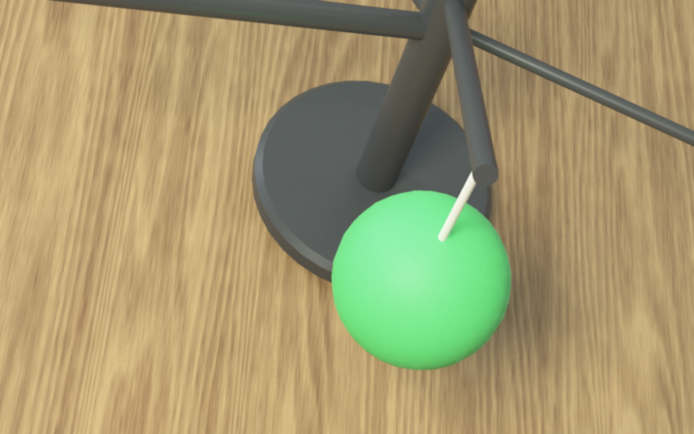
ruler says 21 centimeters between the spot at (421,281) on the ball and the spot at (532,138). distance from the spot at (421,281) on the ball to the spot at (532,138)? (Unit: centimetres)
21 centimeters
